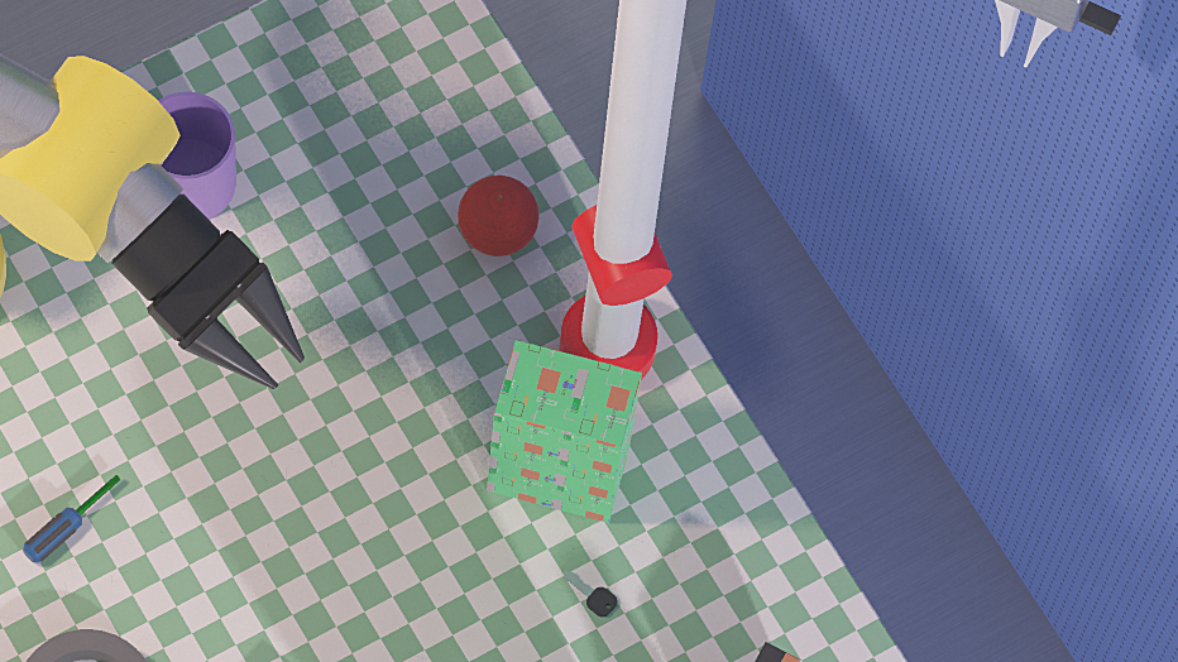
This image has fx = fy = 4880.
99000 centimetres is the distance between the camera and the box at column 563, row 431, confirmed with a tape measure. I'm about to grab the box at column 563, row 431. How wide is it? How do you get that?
99000 centimetres can't be right, so I'll go by the picture.
Distance from the camera ≈ 372.6 cm
Edge pixels: (494, 413), (628, 448)
Span in pixels = √((628 − 494)² + (448 − 413)²) = 138 px
True span = distance from the camera × span in pixels ÷ focal length = 372.6 × 138 ÷ 4880 = 10.5 cm
